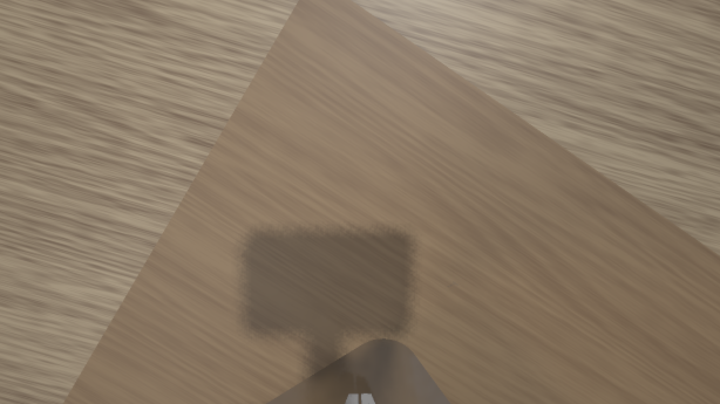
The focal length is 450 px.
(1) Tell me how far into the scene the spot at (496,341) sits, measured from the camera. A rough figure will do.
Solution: approx. 0.19 meters
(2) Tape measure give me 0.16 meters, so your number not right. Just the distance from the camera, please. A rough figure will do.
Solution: 0.16 meters
